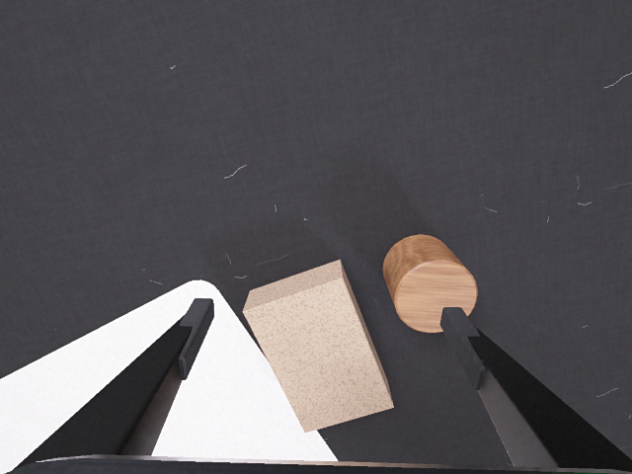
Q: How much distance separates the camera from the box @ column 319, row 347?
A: 22.6 centimeters
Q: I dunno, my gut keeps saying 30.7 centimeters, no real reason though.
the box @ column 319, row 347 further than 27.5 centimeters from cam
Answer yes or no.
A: no
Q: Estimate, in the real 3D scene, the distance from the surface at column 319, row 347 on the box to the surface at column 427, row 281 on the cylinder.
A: 7.7 centimeters
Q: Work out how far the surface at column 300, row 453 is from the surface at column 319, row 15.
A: 29.9 centimeters
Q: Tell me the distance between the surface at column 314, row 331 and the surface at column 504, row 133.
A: 15.6 centimeters
